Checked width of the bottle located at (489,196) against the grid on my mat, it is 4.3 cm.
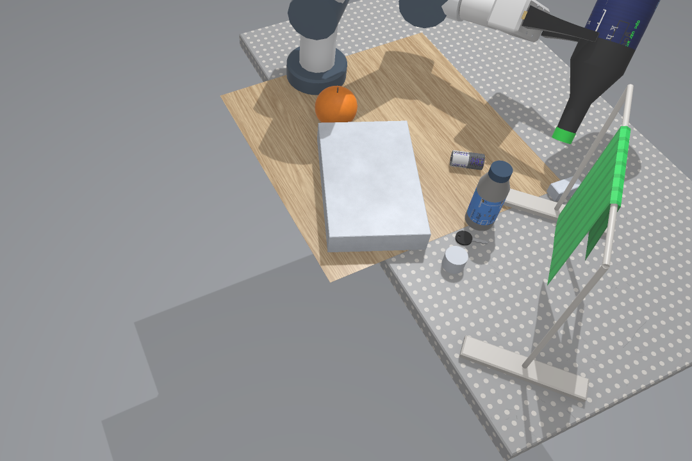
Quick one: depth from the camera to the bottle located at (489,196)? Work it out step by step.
Actual span = 4.3 cm (as stated)
Edge pixels: (475, 189), (503, 201)
Span in pixels = √((503 - 475)² + (201 - 189)²) = 30 px
Focal length ≈ 620 px
Distance = focal length · actual span / span in pixels = 620 · 4.3 / 30 = 88.9 cm
